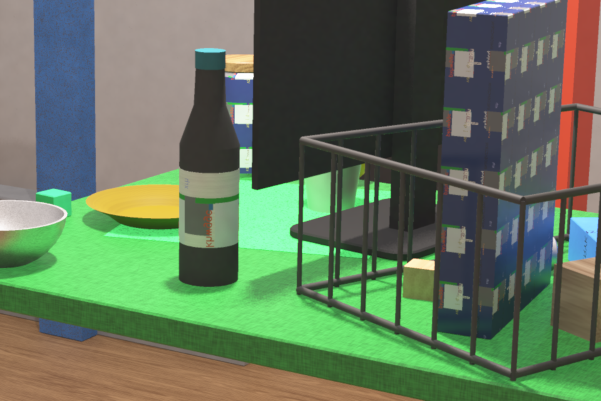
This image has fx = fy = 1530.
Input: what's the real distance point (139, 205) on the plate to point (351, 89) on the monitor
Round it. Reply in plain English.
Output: 0.3 m or so.
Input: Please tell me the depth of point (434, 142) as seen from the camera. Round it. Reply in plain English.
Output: I'd say 1.7 m.
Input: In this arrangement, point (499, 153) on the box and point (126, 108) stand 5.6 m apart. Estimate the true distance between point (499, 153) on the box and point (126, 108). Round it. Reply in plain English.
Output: Based on your figure, 5.6 m.
